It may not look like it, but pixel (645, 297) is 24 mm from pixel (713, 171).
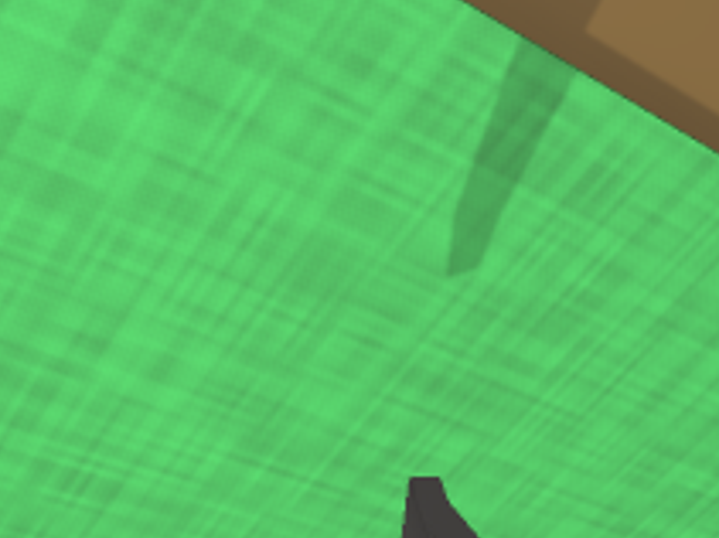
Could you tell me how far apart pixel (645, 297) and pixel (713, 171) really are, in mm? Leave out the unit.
24

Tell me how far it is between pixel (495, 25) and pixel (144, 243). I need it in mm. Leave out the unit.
57

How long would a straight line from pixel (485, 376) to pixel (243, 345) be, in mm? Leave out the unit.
44

